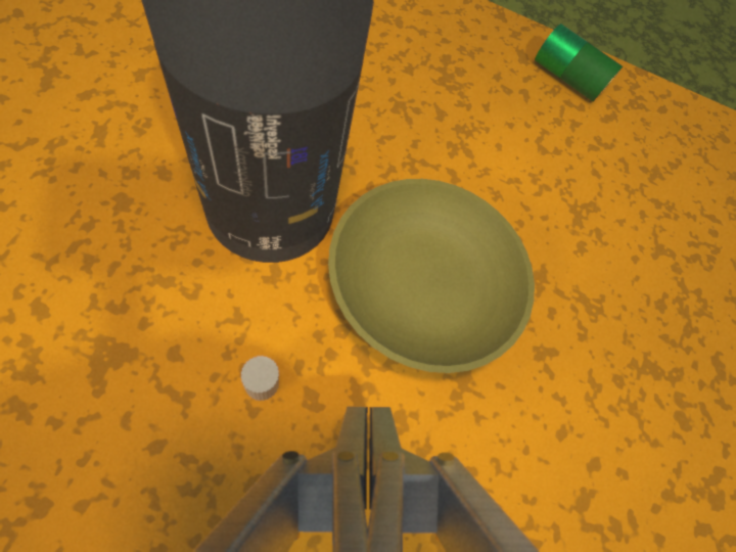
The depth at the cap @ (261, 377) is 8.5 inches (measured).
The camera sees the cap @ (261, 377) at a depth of 8.5 inches.
